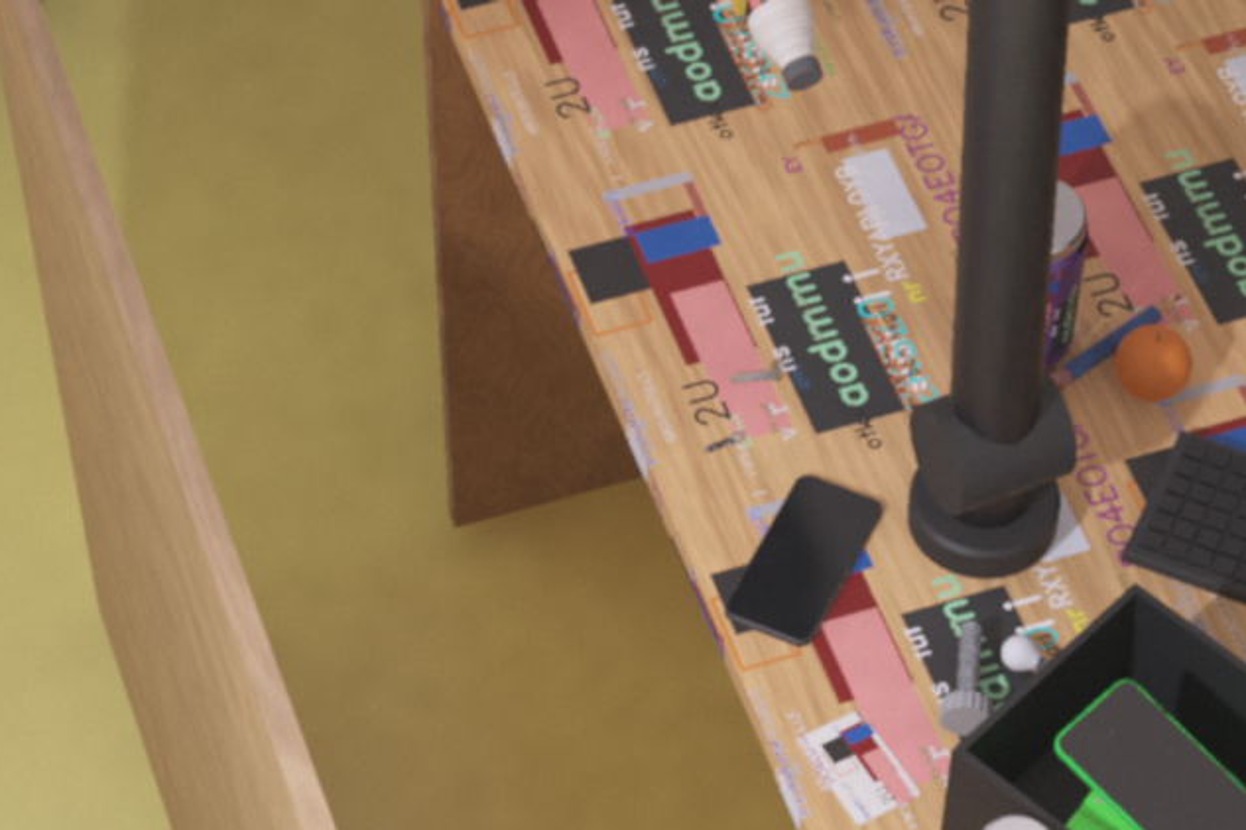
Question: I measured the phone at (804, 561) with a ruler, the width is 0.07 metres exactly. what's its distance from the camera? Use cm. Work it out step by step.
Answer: Physical size = 7.0 cm, as given
Endpoints: (761, 537), (844, 583)
Size in pixels = √((844 − 761)² + (583 − 537)²) = 95 px
Focal length ≈ 3910 px
Depth = focal length × physical size ÷ size in pixels = 3910 × 7.0 ÷ 95 = 288.1 cm
